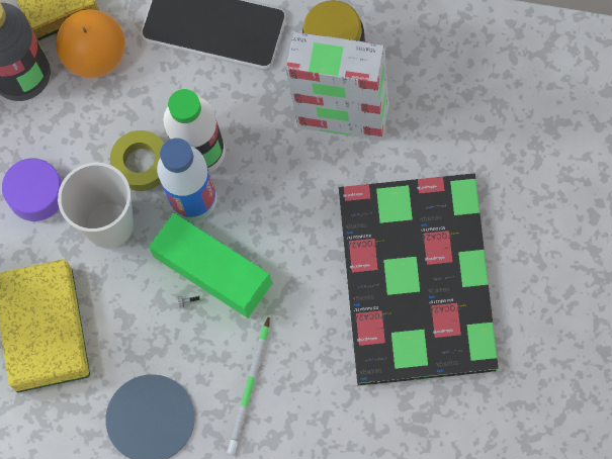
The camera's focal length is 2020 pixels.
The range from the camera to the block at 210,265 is 6.5 ft.
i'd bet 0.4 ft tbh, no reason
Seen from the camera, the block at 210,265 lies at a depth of 6.5 ft.
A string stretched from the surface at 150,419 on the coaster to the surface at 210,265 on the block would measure 0.5 ft.
